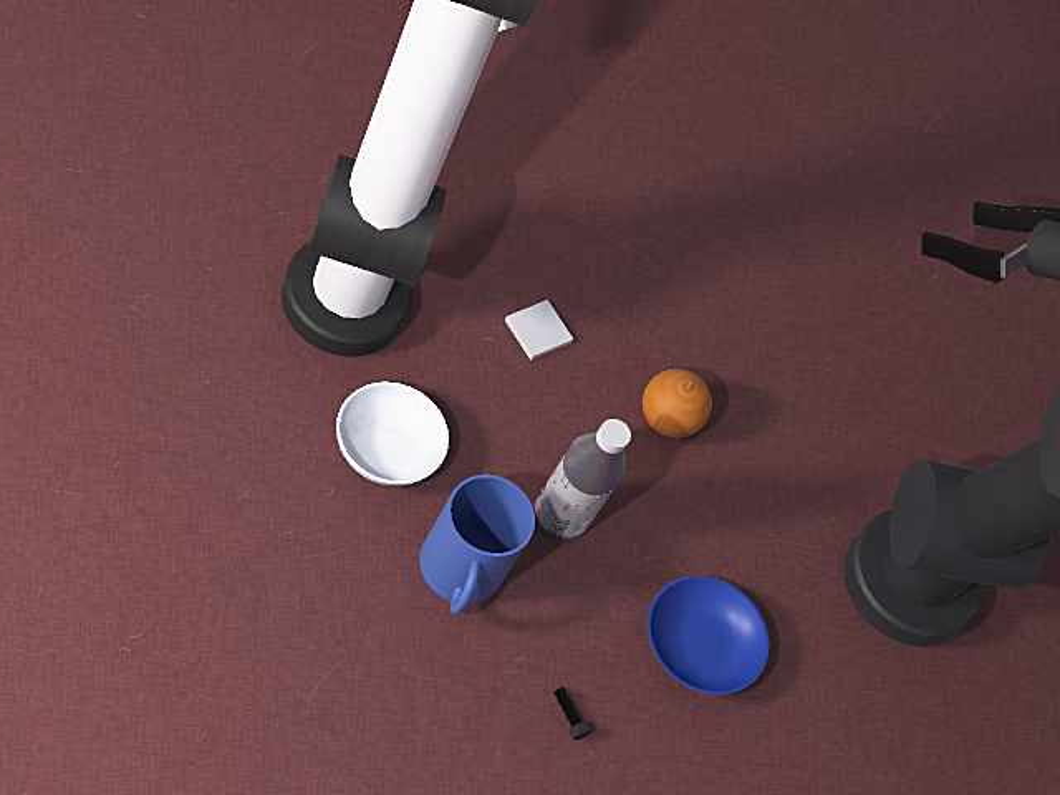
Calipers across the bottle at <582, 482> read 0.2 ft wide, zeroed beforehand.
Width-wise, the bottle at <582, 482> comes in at 0.2 ft.
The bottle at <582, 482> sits 7.7 ft from the camera.
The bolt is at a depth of 7.7 ft.
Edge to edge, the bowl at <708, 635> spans 0.4 ft.
